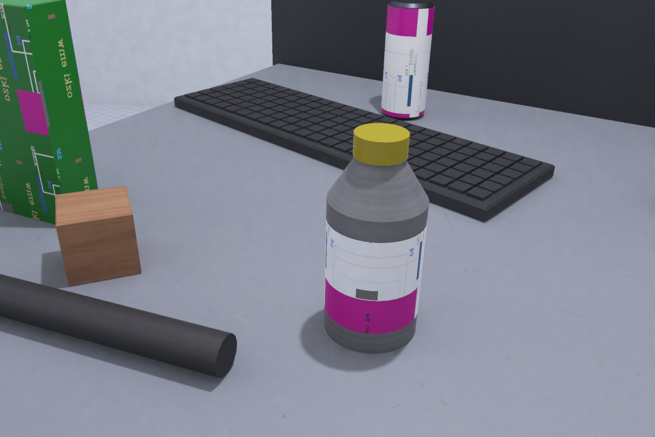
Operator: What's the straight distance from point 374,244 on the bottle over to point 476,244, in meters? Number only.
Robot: 0.177
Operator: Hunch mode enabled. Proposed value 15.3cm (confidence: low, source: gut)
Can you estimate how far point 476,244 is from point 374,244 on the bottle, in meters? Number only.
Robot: 0.177
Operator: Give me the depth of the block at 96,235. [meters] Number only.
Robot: 0.407
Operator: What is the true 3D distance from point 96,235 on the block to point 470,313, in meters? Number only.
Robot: 0.251
